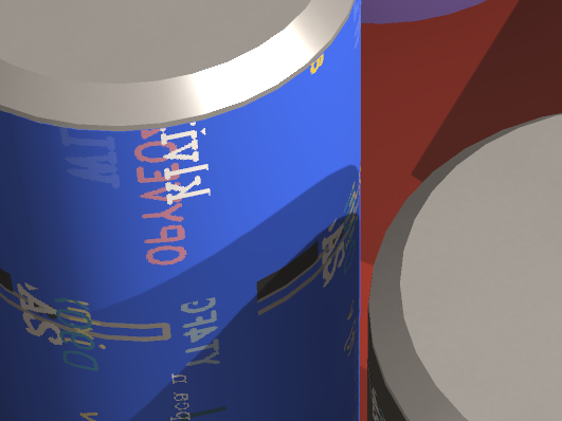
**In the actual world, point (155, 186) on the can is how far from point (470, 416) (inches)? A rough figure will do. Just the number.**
2

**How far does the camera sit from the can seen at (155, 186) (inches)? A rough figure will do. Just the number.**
11

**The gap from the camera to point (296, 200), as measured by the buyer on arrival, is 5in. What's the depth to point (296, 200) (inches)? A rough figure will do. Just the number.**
5

